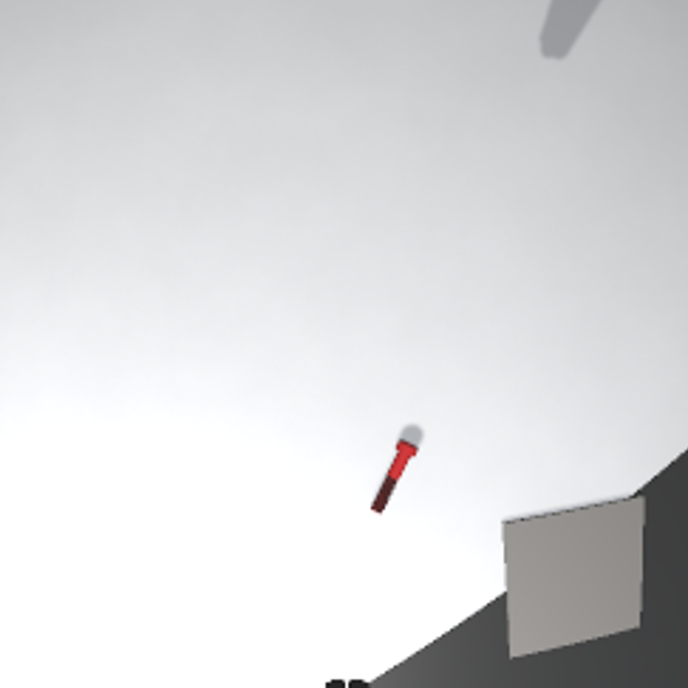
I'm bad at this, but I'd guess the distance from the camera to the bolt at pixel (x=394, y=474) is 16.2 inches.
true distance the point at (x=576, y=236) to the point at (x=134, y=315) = 10.2 inches.
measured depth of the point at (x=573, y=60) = 12.7 inches.
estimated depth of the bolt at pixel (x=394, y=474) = 12.5 inches.
